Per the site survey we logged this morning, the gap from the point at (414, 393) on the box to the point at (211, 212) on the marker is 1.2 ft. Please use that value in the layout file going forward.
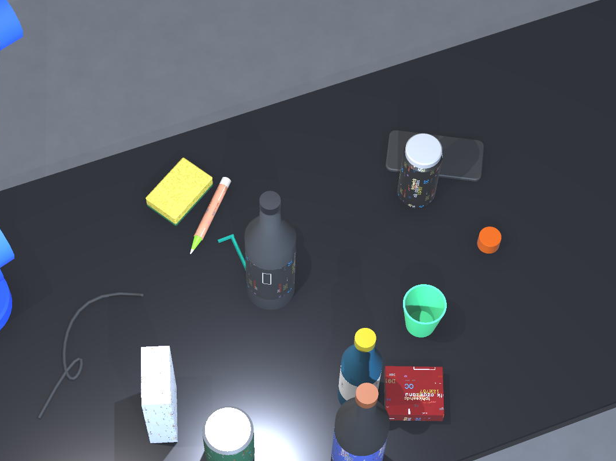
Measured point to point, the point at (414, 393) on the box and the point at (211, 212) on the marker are 1.2 ft apart.
